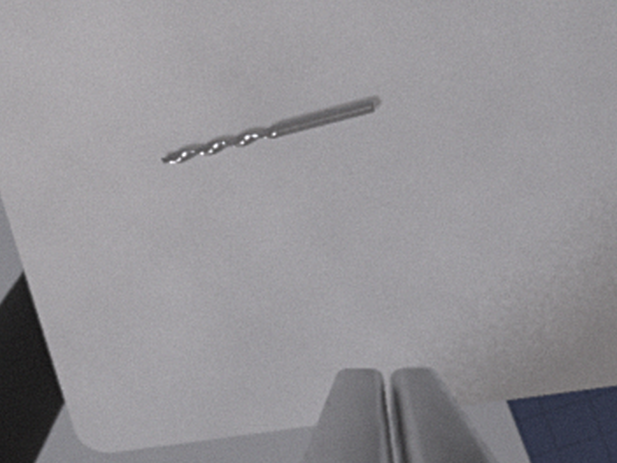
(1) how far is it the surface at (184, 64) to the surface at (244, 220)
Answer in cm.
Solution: 4.6 cm
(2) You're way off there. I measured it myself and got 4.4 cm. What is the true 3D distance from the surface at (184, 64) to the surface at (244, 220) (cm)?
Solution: 4.4 cm
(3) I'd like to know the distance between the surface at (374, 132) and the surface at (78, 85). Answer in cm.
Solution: 7.5 cm
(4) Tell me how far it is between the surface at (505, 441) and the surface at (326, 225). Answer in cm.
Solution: 78.9 cm
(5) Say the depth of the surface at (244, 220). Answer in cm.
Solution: 24.5 cm
